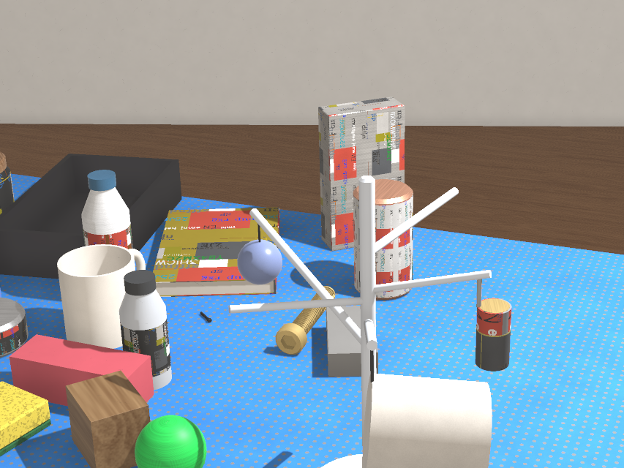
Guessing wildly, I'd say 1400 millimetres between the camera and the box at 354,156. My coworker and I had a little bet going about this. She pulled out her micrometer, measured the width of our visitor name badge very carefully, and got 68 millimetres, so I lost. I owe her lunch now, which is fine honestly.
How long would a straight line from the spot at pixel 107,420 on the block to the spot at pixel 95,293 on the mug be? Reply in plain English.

Straight-line distance, the spot at pixel 107,420 on the block to the spot at pixel 95,293 on the mug: 225 millimetres.

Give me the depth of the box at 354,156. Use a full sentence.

The distance from the camera to the box at 354,156 is 1457 millimetres.

